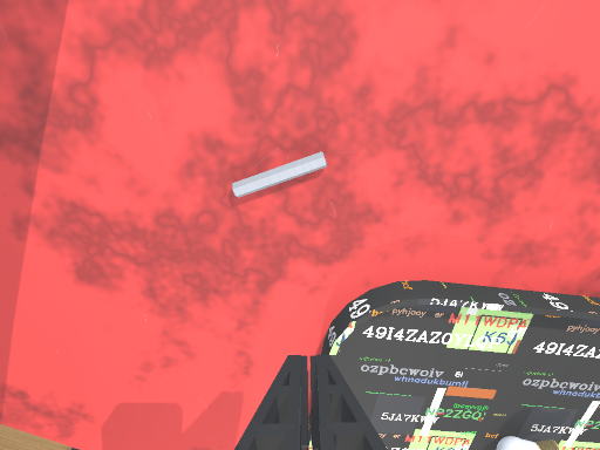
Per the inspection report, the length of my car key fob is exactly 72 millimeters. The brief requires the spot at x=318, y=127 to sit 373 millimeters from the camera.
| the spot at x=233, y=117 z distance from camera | 176 millimeters |
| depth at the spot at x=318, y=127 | 178 millimeters |
